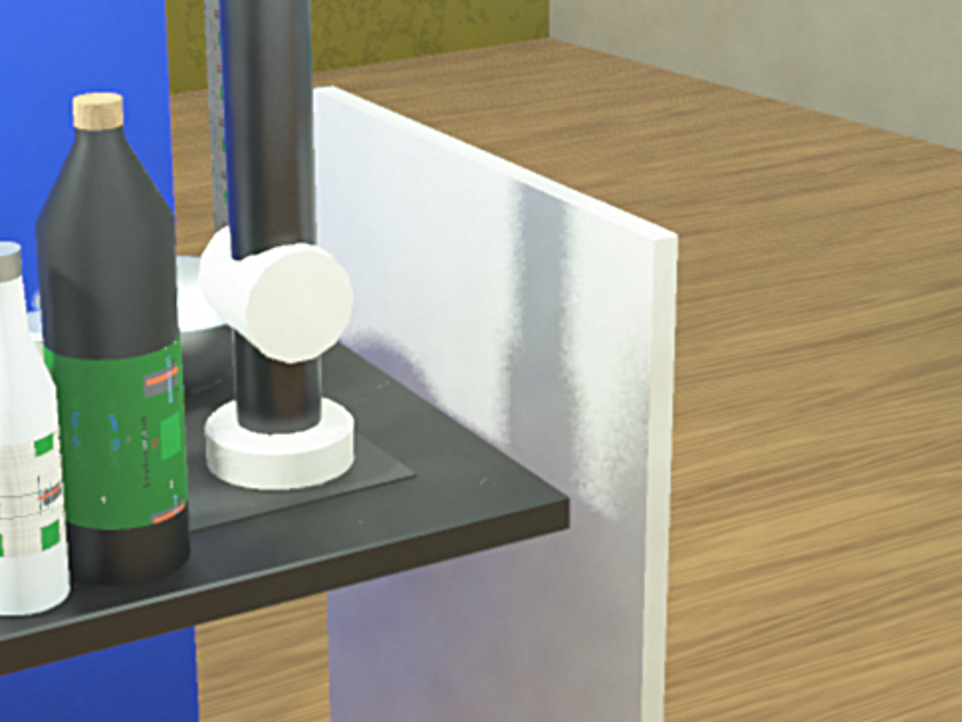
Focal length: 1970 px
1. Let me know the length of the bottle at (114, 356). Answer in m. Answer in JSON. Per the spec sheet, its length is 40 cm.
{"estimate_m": 0.4}
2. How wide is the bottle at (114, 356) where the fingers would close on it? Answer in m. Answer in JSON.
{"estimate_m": 0.11}
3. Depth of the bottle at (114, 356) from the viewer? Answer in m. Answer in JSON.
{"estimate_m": 1.54}
